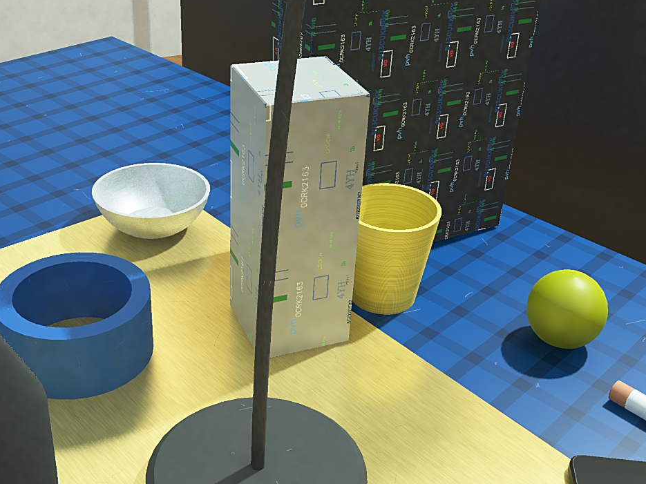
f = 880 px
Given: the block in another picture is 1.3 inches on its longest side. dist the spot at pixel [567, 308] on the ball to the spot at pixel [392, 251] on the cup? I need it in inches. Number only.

5

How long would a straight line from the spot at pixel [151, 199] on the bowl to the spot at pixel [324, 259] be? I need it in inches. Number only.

10

